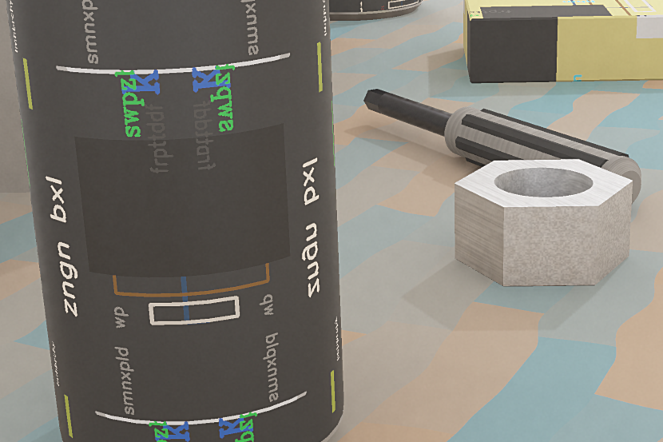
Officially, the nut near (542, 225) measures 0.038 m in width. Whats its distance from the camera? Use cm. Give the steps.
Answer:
True size = 3.8 cm (given)
Endpoints: (455, 224), (631, 221)
Apparent size = sqrt((631 - 455)^2 + (224 - 221)^2) = 176 px
Focal length ≈ 1270 px
Depth = focal length * true size / apparent size = 1270 * 3.8 / 176 = 27.4 cm
